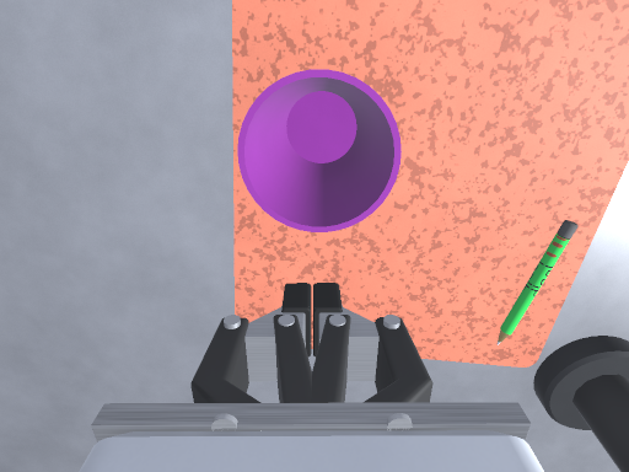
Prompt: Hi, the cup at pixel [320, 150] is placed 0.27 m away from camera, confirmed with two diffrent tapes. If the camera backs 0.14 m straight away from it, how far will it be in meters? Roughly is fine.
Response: 0.41 m

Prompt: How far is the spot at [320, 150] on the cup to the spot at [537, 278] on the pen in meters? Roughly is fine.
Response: 0.21 m

